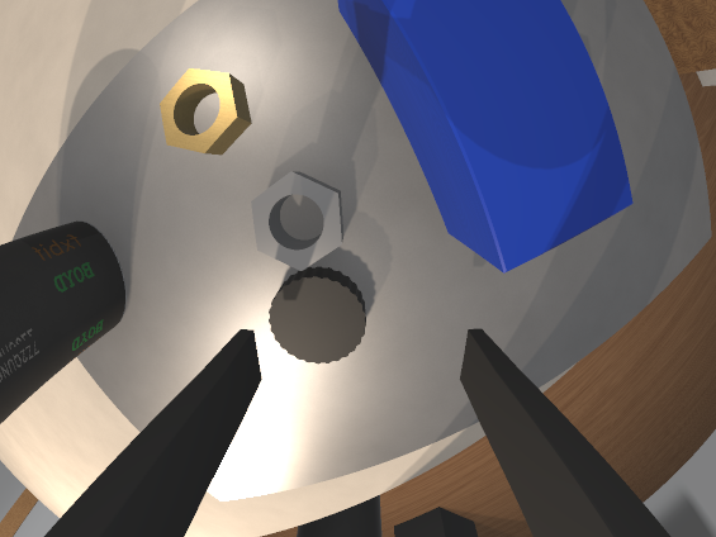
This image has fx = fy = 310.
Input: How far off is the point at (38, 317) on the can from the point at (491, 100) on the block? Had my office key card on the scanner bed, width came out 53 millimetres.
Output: I get 164 millimetres.
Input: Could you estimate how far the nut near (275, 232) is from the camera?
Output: 115 millimetres, roughly.
